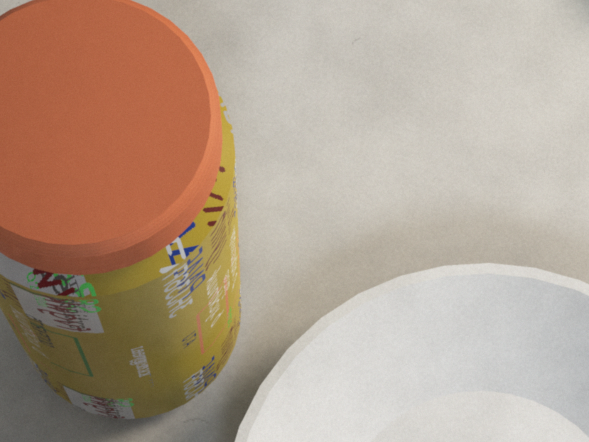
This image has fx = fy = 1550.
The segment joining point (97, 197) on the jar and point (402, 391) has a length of 154 millimetres.
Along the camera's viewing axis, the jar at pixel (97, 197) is 300 millimetres out.
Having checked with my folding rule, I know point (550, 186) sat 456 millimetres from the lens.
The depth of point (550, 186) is 456 millimetres.
